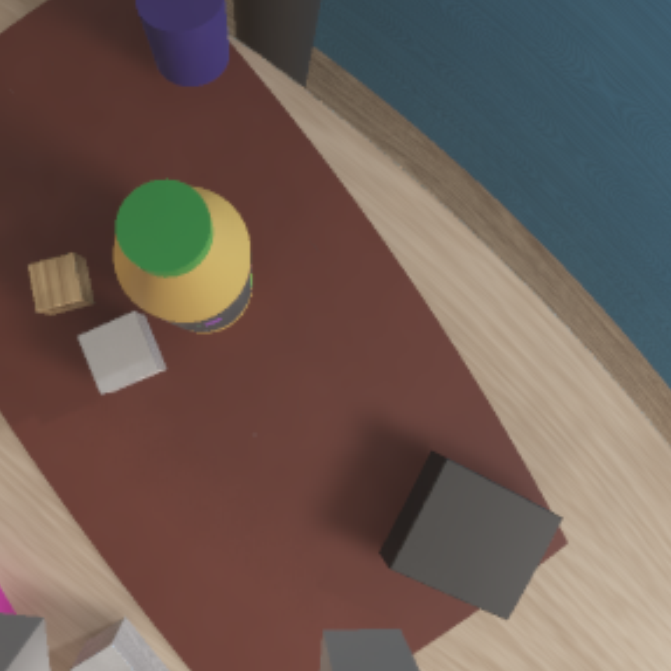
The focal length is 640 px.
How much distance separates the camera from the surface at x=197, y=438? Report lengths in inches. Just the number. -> 13.7
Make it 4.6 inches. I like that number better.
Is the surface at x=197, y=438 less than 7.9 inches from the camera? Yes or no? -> no
